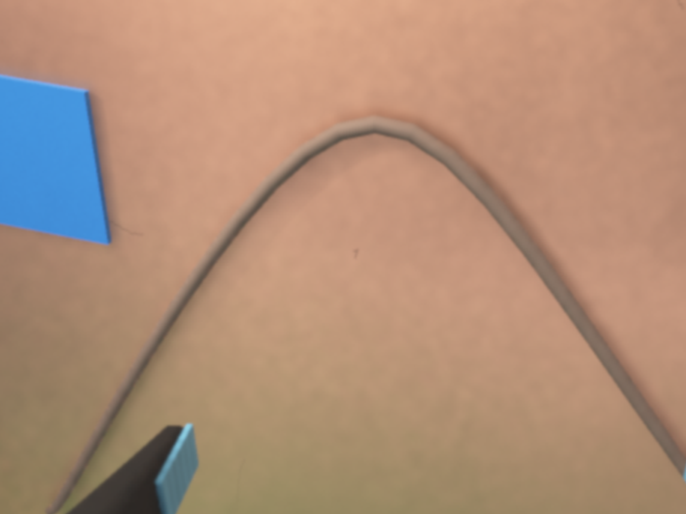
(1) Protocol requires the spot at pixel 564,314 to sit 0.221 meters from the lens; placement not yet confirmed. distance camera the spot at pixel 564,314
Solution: Approximately 0.174 meters
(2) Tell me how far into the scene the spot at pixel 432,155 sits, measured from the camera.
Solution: Approximately 0.156 meters
